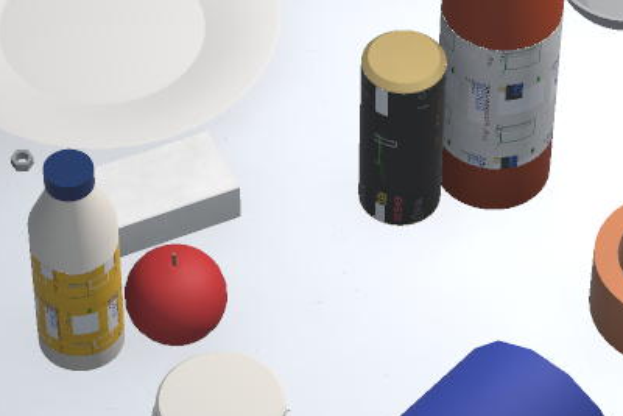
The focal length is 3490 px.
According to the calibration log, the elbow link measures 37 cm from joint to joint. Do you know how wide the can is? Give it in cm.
I'd put it at 5 cm.

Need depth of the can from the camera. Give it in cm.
217 cm or so.

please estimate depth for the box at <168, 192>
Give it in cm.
About 222 cm.

